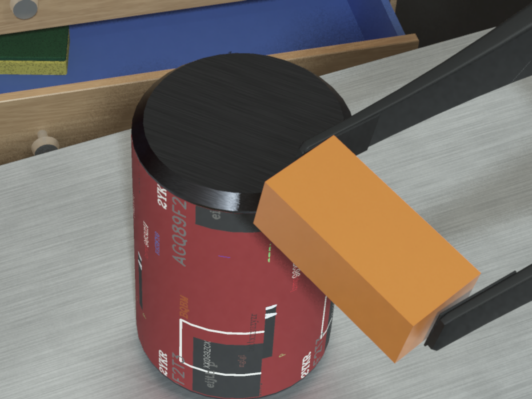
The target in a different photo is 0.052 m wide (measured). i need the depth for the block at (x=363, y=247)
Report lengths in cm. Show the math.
Real size ≈ 3.1 cm
Opposite edges: (319, 287), (404, 201)
Apparent size = √((404 − 319)² + (287 − 201)²) = 121 px
Focal length ≈ 1520 px
Depth = focal length × real size ÷ apparent size = 1520 × 3.1 ÷ 121 = 38.9 cm
